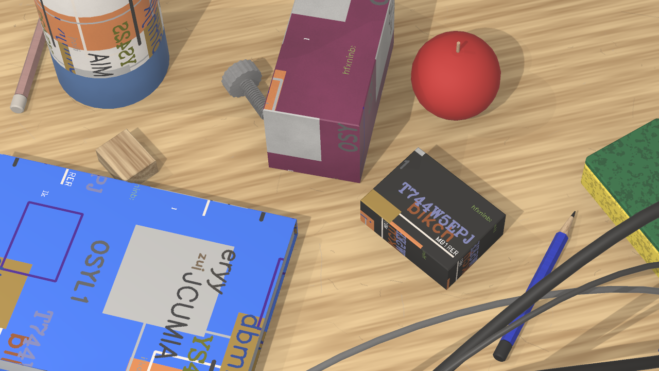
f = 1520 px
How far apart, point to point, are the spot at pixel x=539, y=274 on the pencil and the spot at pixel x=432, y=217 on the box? approx. 85 millimeters
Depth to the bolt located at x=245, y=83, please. approx. 1139 millimeters
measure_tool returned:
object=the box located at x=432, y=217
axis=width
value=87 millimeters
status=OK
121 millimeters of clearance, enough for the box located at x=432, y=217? yes
